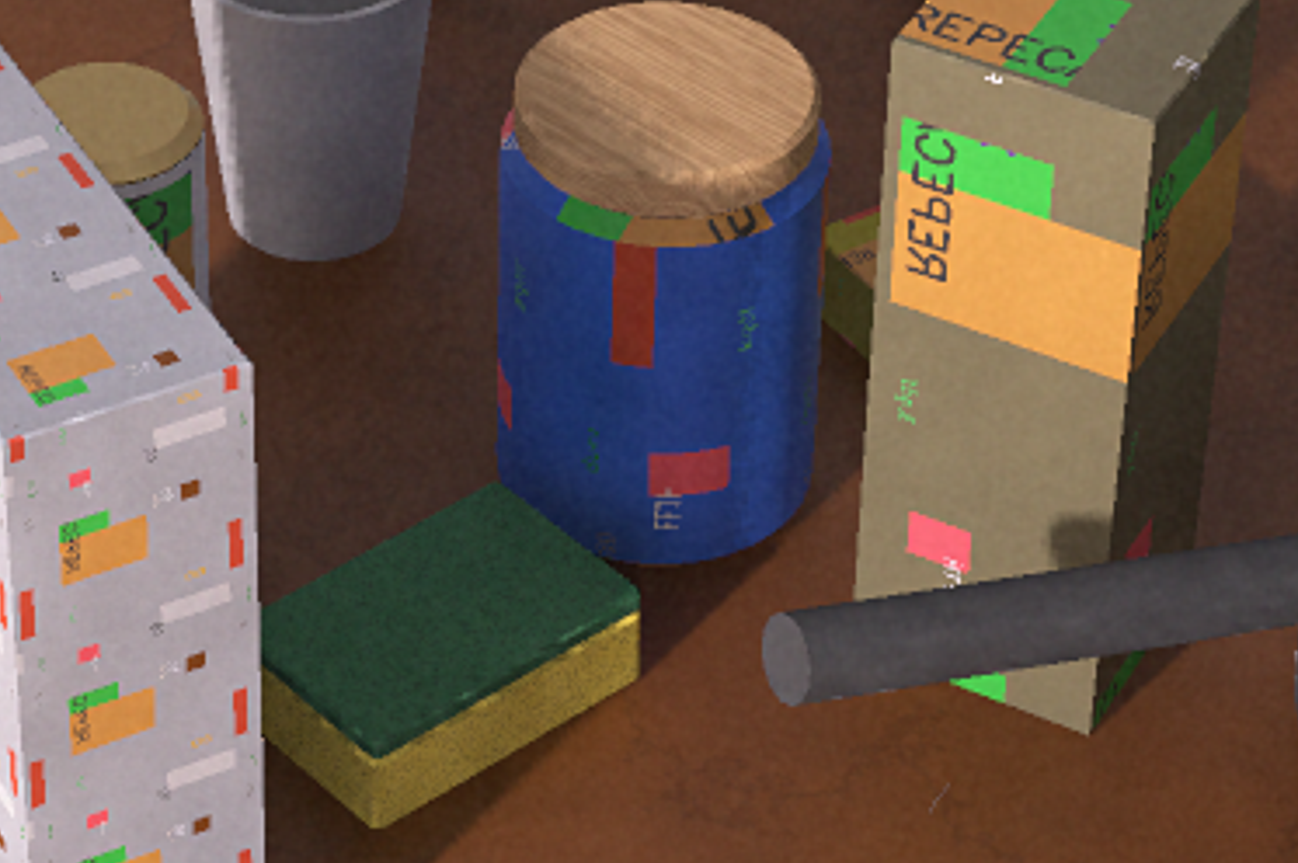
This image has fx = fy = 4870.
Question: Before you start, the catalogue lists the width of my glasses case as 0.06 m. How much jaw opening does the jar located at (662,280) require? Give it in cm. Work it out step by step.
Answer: Depth ≈ 129.7 cm
Edge pixels: (500, 278), (824, 290)
Apparent size = √((824 − 500)² + (290 − 278)²) = 324 px
Real size = depth × apparent size / focal length = 129.7 × 324 / 4870 = 8.6 cm
